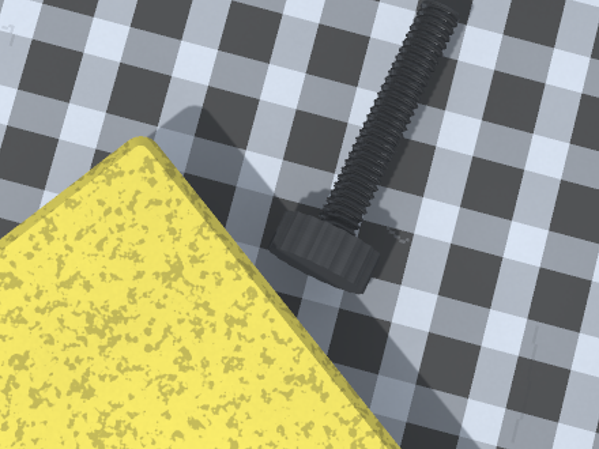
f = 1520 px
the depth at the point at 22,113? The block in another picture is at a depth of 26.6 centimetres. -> 28.4 centimetres
